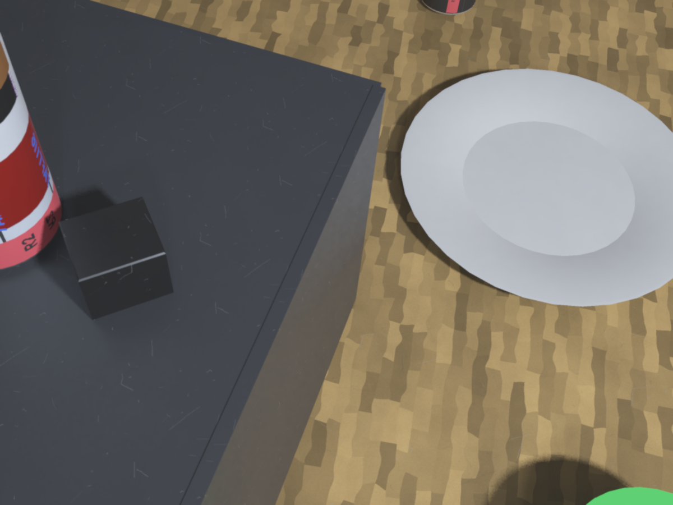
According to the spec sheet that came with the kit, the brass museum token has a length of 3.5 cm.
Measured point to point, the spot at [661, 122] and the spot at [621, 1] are 17 cm apart.
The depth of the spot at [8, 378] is 32 cm.
